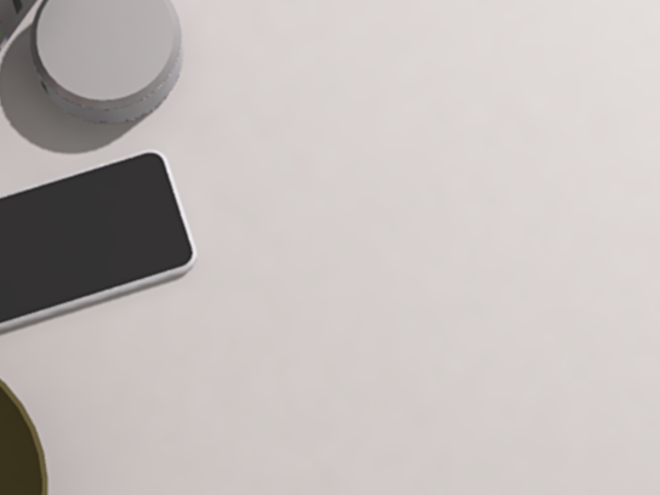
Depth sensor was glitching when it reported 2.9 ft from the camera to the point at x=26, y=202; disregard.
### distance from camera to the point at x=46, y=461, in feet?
5.1

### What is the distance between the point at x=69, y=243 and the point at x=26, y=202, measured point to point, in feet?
0.1

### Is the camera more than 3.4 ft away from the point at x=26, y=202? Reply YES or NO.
YES

